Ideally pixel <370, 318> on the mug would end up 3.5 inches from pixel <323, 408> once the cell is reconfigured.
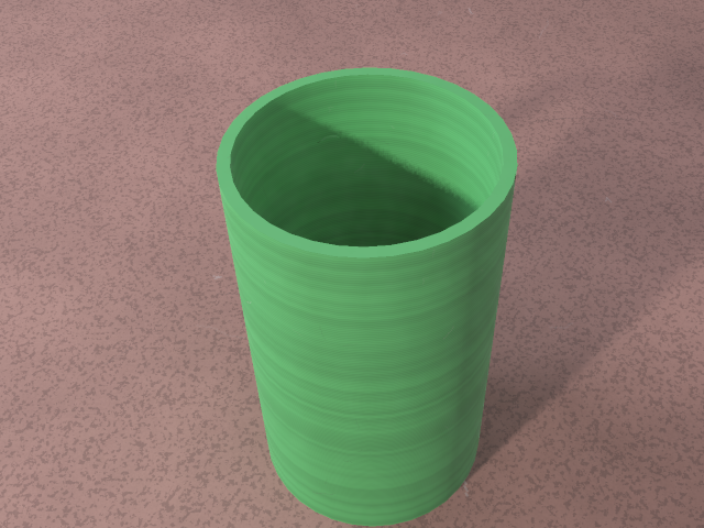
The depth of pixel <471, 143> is 8 inches.
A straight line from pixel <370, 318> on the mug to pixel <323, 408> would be 1.5 inches long.
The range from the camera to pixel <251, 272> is 7.2 inches.
